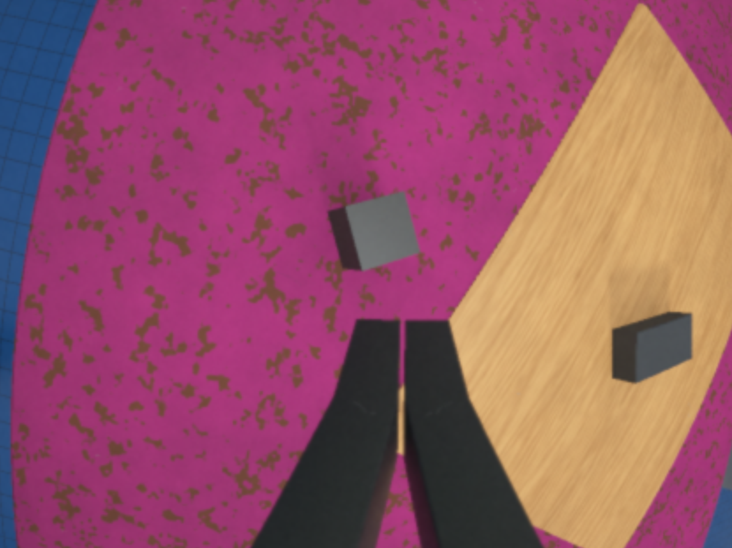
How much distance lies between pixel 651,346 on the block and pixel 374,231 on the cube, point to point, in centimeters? 24.6 cm
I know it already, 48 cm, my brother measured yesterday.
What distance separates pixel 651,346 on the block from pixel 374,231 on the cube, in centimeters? 48 cm
